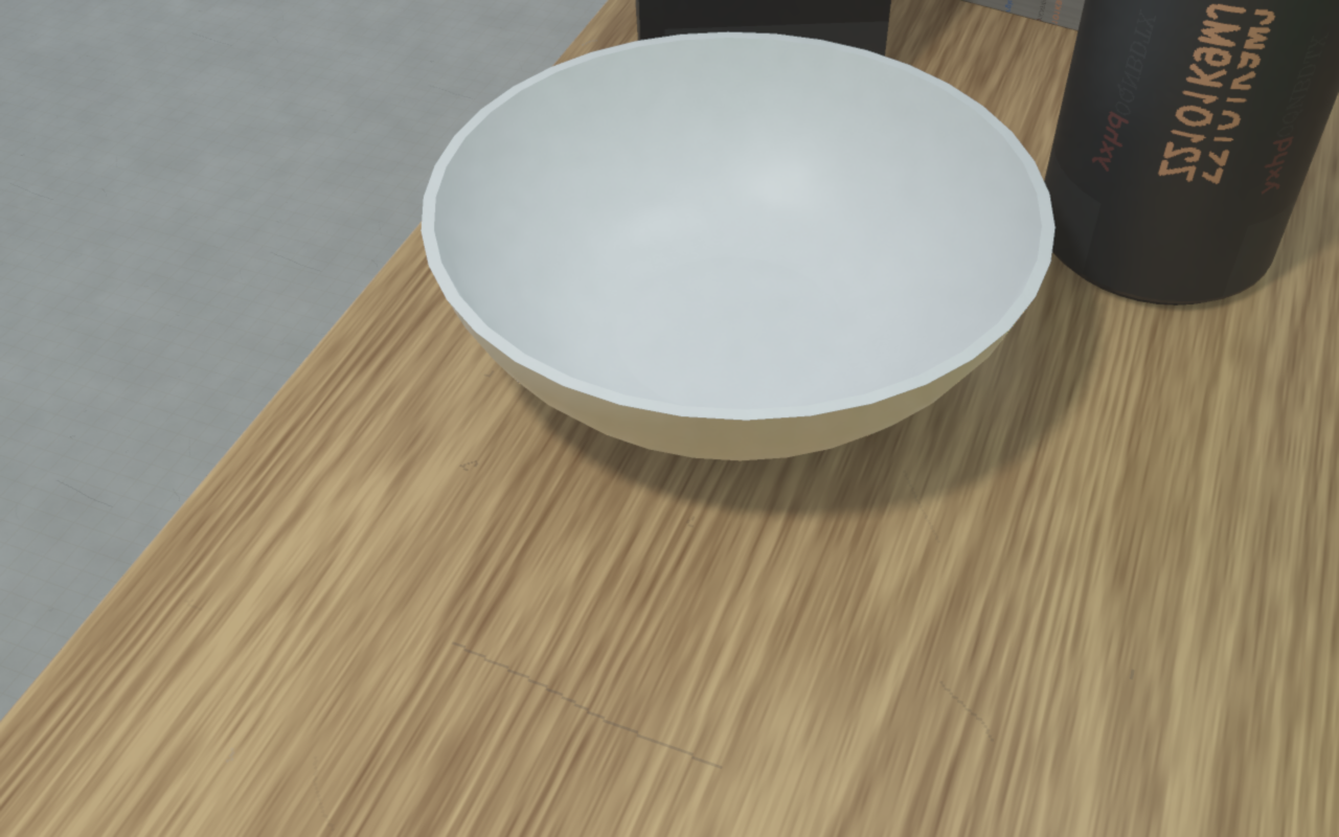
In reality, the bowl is 15 centimetres wide.
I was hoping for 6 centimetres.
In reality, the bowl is 15 centimetres wide.
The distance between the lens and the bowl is 39 centimetres.
